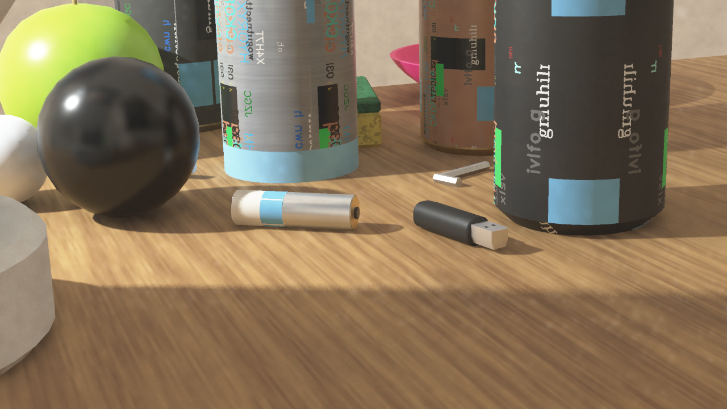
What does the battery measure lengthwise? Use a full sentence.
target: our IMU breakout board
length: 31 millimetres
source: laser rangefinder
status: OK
The span of the battery along its longest direction is 52 millimetres.
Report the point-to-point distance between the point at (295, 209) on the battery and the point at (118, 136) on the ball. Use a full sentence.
A straight line from the point at (295, 209) on the battery to the point at (118, 136) on the ball would be 74 millimetres long.
